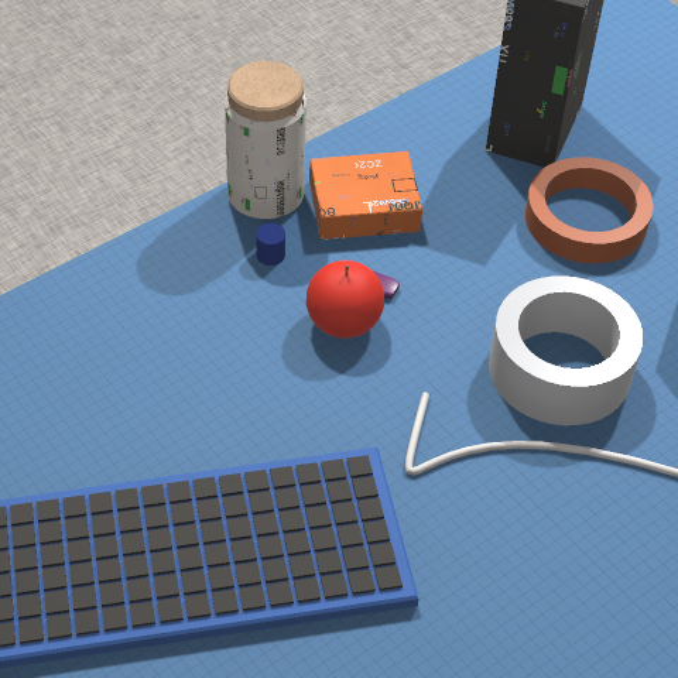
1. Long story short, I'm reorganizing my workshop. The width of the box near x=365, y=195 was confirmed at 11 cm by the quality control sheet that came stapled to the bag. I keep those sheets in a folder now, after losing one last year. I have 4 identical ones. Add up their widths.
That comes to 44 cm.
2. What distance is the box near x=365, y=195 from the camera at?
155.7 cm from the camera.
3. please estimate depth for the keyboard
The camera is 129.4 cm from the keyboard.
